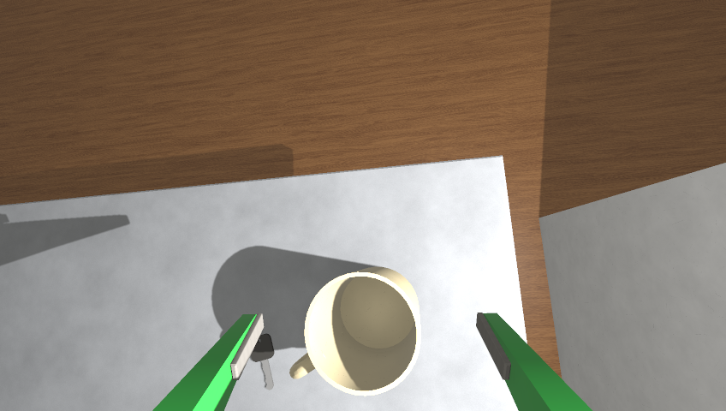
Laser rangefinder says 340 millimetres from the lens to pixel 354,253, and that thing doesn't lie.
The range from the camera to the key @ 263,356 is 336 millimetres.
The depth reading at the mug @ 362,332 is 323 millimetres.
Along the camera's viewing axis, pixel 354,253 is 340 millimetres out.
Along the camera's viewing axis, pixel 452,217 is 330 millimetres out.
